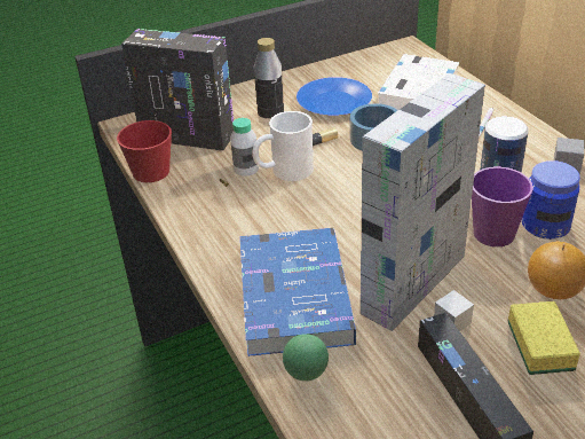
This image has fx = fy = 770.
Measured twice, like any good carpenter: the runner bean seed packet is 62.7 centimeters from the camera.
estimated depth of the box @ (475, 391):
87.9 centimeters
